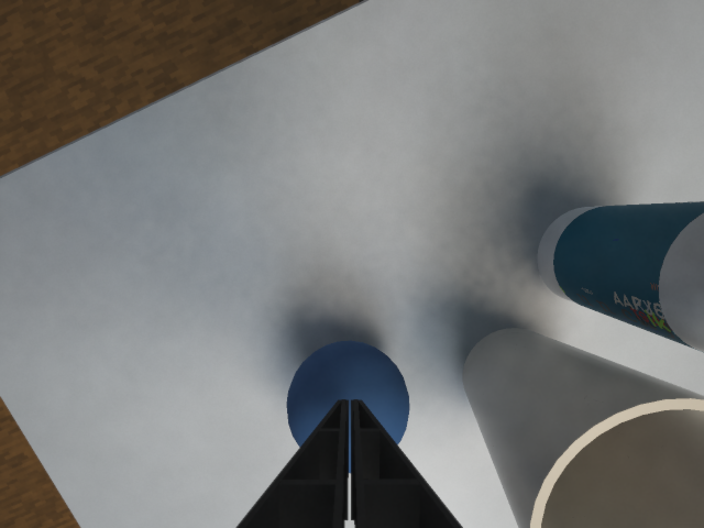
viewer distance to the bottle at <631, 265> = 12.3 centimetres
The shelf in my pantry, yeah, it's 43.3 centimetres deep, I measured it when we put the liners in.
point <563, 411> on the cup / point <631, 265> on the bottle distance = 5.7 centimetres
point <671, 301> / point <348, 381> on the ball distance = 11 centimetres
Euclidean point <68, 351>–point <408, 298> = 18.2 centimetres
